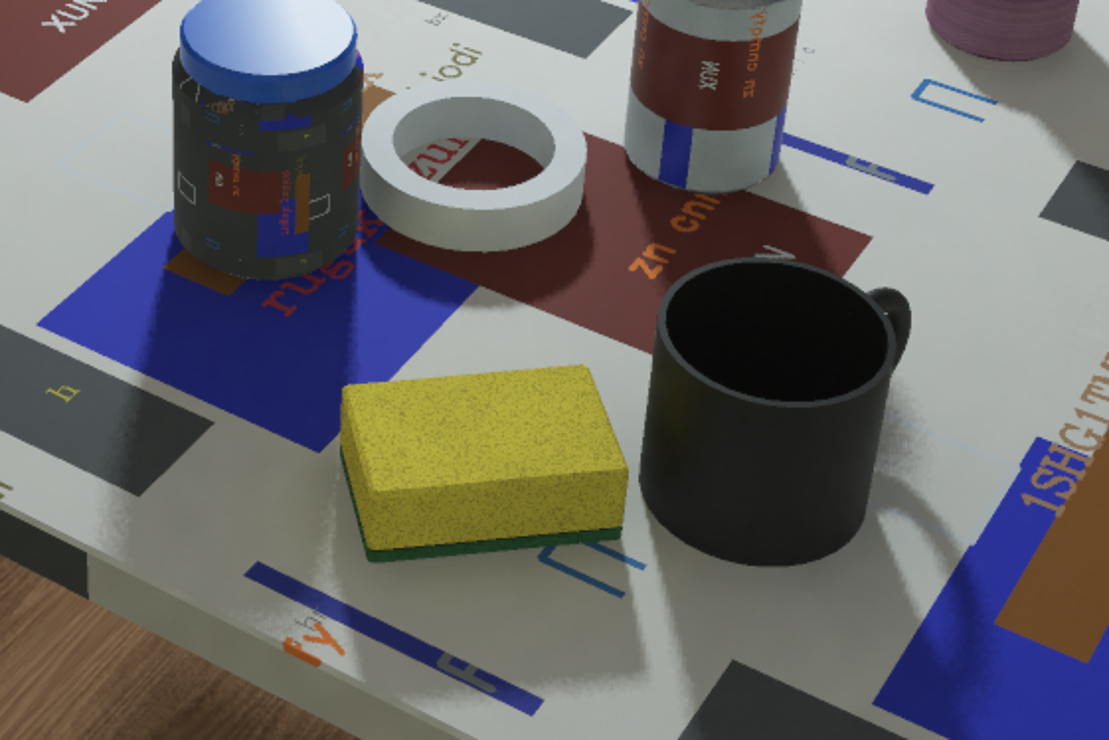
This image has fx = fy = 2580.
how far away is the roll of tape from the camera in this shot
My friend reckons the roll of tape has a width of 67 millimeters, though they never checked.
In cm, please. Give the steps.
Actual size ≈ 10.3 cm
Edges: (360, 165), (584, 165)
Size in pixels = 584 - 360 = 224 px
Distance = focal length × actual size / size in pixels = 2580 × 10.3 / 224 = 118.6 cm
